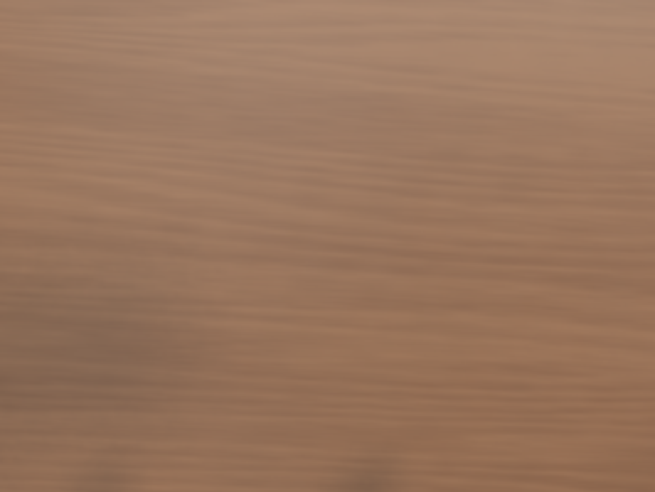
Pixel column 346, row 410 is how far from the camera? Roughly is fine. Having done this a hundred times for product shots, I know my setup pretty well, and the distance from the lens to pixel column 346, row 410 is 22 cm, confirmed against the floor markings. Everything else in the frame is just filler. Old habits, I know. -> The depth is 22 cm.
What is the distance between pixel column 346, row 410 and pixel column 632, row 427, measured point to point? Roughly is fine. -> 9 cm
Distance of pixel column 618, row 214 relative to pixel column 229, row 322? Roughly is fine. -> Straight line: 12 cm.
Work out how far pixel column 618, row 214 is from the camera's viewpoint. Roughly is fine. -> 20 cm from the camera.
